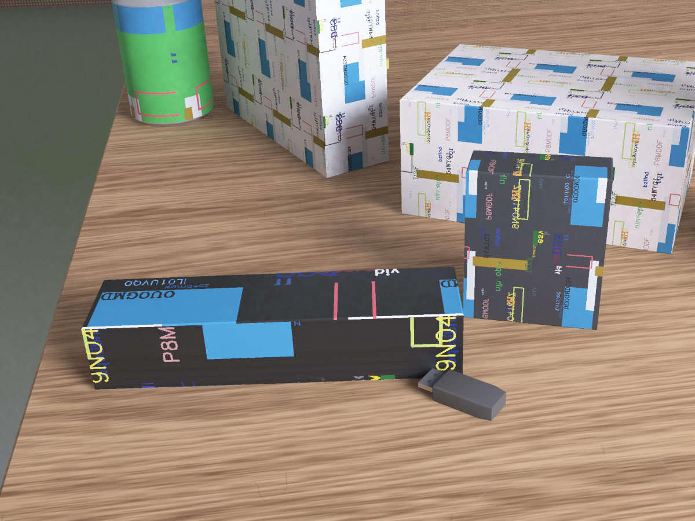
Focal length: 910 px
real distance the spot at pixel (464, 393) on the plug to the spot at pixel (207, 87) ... 46 centimetres
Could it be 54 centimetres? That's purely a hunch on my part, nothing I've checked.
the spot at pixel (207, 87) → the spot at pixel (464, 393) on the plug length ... 46 centimetres
